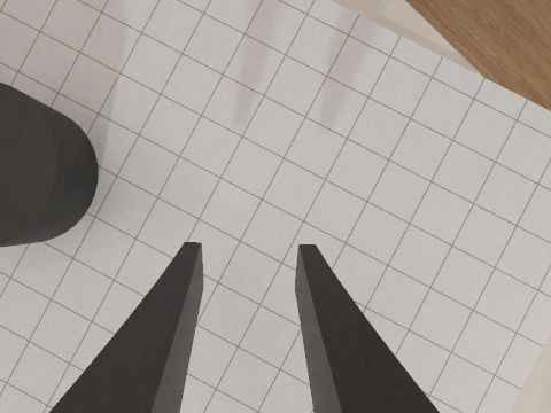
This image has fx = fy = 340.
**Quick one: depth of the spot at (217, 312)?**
14.2 centimeters

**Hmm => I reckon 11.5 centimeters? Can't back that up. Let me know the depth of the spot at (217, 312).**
14.2 centimeters

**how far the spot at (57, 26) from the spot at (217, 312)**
14.3 centimeters

